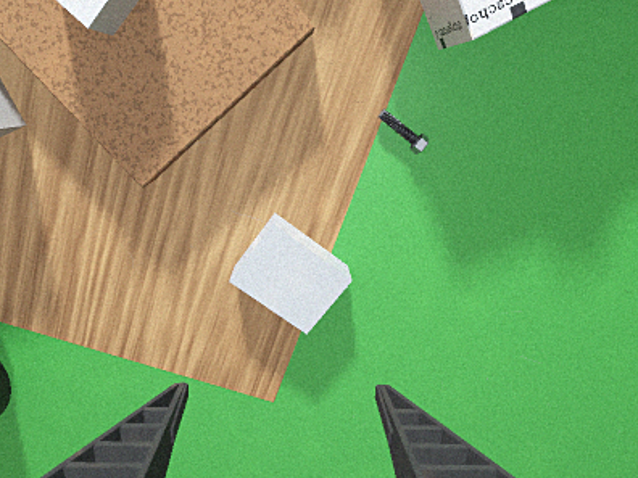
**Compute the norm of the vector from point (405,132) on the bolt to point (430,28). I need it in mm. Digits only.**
53

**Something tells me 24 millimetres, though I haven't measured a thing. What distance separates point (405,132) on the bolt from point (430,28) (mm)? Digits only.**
53

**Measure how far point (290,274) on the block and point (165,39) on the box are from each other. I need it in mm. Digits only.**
132

